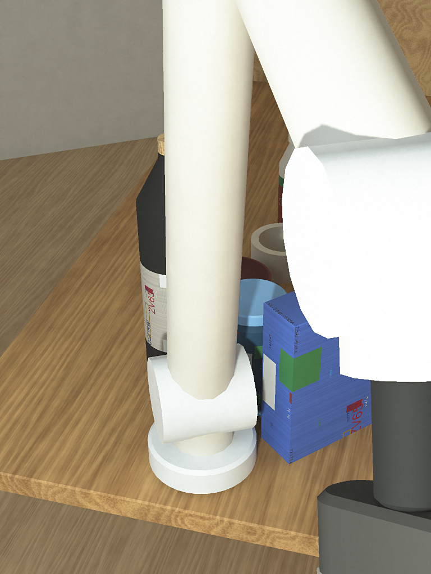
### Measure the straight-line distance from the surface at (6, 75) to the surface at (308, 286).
Approximately 329.5 cm.

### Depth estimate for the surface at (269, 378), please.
Approximately 98.5 cm.

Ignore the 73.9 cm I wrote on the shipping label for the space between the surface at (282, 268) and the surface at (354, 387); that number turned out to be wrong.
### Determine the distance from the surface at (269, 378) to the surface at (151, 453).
Approximately 15.3 cm.

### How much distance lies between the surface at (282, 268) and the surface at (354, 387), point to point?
Approximately 33.6 cm.

